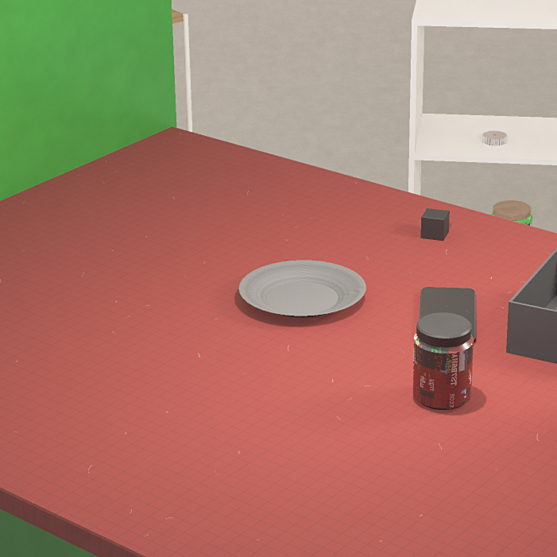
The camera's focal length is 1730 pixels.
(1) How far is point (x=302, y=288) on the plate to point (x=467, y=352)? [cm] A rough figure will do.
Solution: 38
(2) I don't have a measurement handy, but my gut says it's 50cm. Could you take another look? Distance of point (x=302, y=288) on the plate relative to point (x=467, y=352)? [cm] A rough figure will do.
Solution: 38
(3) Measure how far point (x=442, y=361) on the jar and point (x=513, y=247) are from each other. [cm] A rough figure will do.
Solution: 49
